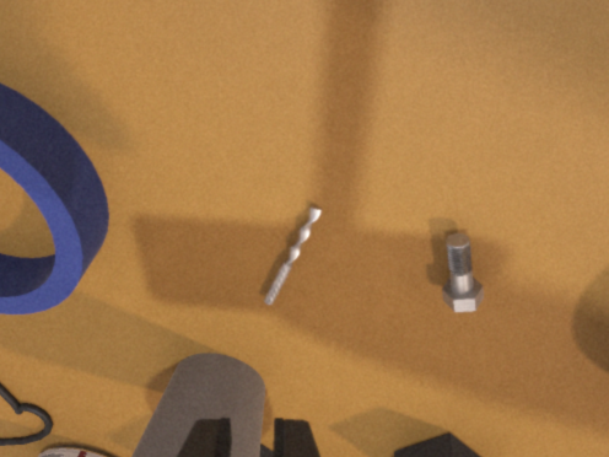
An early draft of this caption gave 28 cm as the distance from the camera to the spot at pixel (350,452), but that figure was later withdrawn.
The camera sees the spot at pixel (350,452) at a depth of 29 cm.
